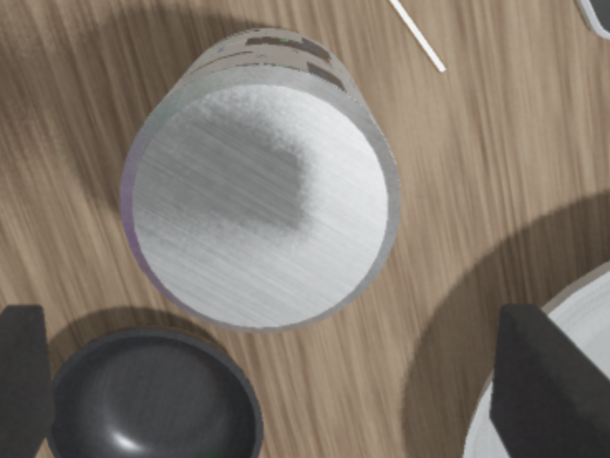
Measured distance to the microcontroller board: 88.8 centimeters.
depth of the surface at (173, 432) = 34 centimeters
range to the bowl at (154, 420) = 33.8 centimeters
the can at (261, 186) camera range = 19.2 centimeters
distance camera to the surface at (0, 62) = 28.7 centimeters
